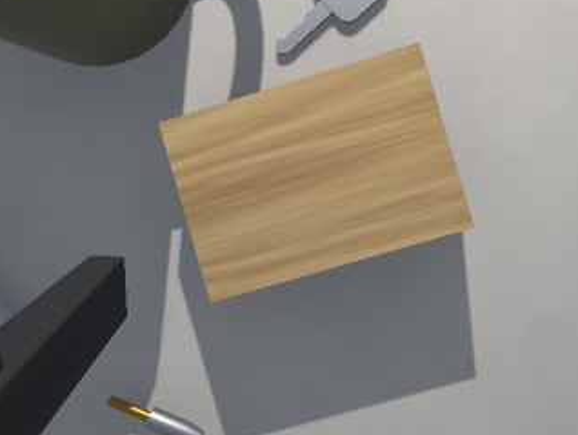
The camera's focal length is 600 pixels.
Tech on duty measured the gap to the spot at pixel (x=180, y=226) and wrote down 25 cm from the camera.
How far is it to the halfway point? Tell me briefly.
That would be 12.5 cm.
